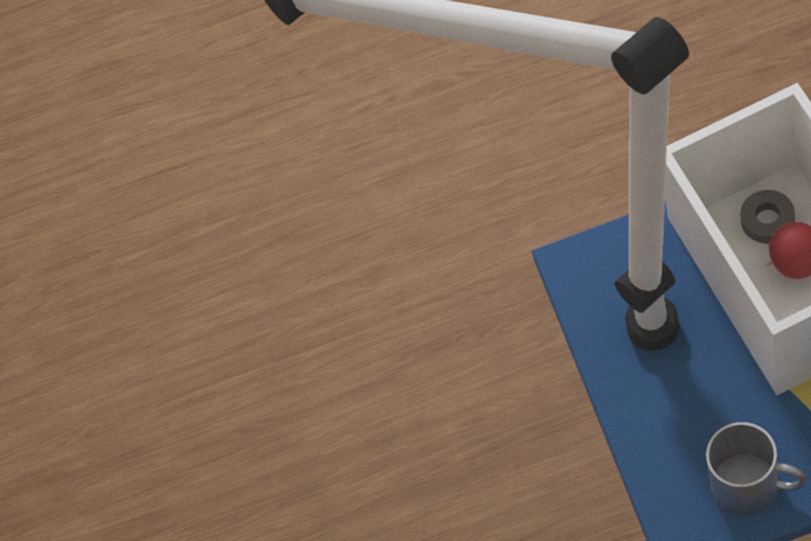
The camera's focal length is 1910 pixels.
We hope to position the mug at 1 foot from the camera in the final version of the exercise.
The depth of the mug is 7.8 feet.
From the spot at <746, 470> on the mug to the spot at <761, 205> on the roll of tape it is 1.2 feet.
